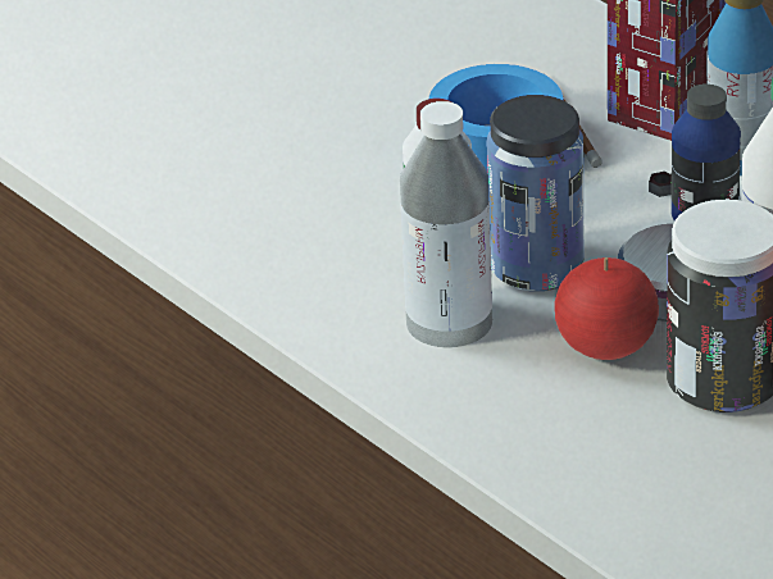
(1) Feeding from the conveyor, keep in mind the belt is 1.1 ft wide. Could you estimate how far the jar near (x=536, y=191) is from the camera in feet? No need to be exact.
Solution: Roughly 8 ft
